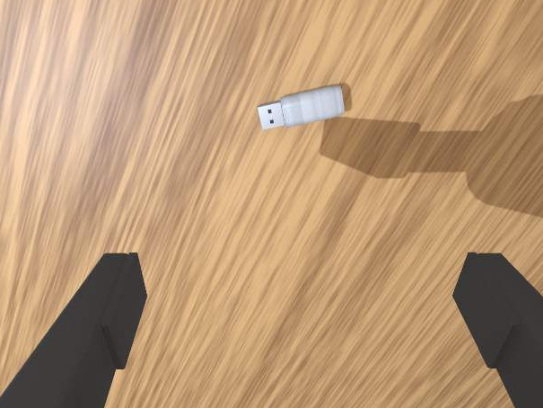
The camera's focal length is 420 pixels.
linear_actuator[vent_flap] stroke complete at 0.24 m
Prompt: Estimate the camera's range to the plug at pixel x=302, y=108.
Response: Approx. 0.209 m

